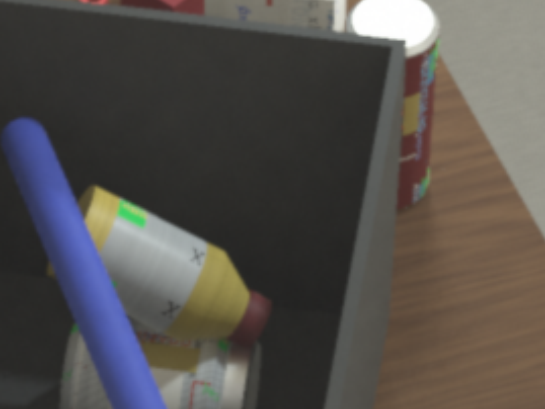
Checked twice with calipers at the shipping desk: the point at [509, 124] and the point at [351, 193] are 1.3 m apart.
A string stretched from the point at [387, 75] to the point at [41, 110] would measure 0.2 m.
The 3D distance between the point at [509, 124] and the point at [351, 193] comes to 1.3 m.
